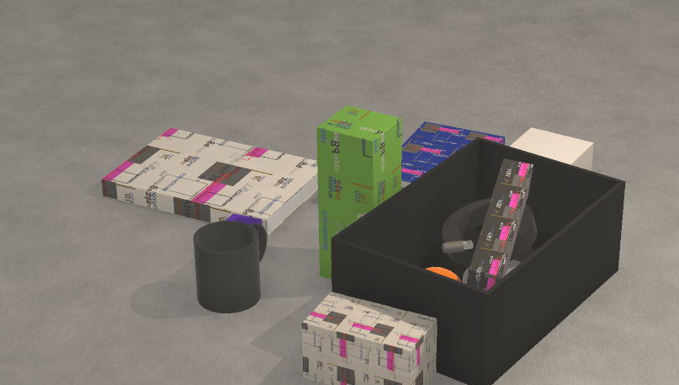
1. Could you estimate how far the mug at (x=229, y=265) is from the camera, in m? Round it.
1.8 m
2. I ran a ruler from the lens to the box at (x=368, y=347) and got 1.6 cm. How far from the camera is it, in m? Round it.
Roughly 1.6 m. The 1.6 cm figure must have the wrong number or unit.
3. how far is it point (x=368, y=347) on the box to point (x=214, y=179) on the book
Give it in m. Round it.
0.5 m
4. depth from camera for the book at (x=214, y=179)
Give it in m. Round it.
2 m
